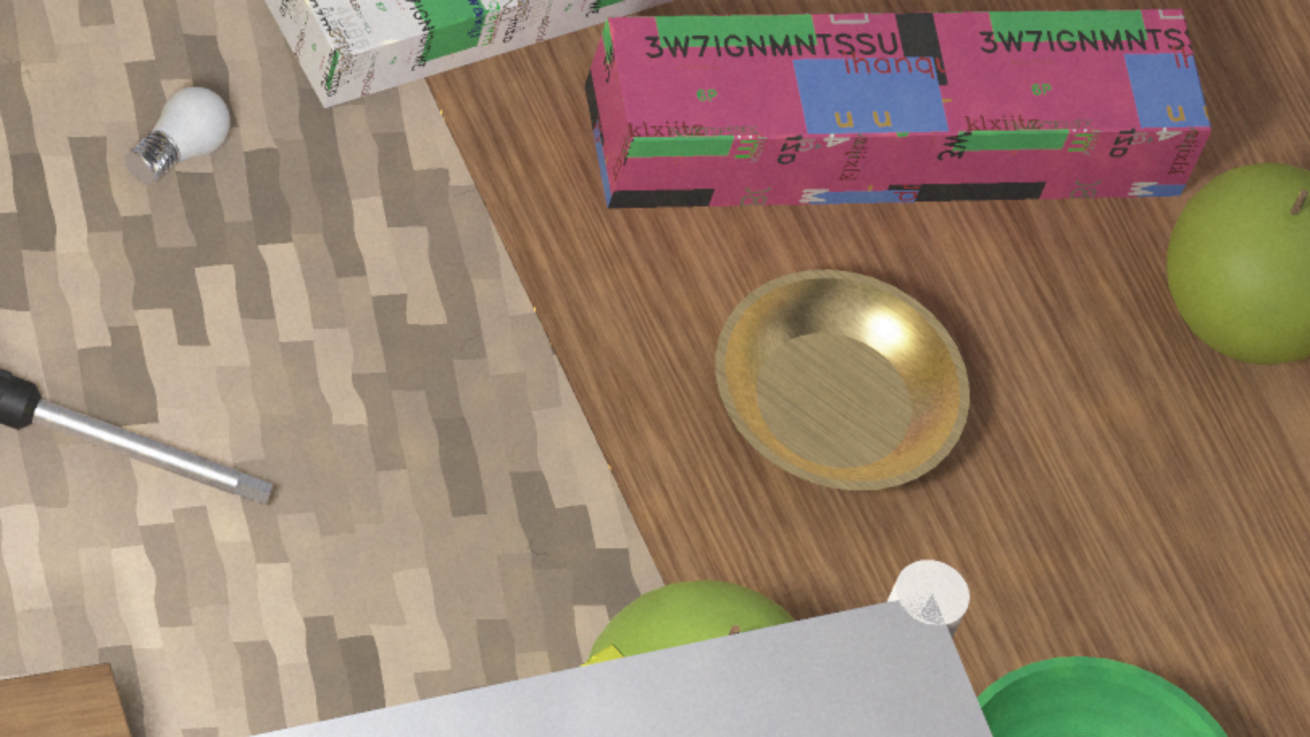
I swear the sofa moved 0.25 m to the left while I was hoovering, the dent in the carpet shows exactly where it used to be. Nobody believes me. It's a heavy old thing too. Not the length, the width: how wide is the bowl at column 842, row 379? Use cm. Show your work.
Depth ≈ 193.9 cm
Edge pixels: (717, 379), (967, 379)
Size in the image = 967 − 717 = 250 px
Focal length ≈ 6600 px
True size = depth × size in the image ÷ focal length = 193.9 × 250 ÷ 6600 = 7.3 cm
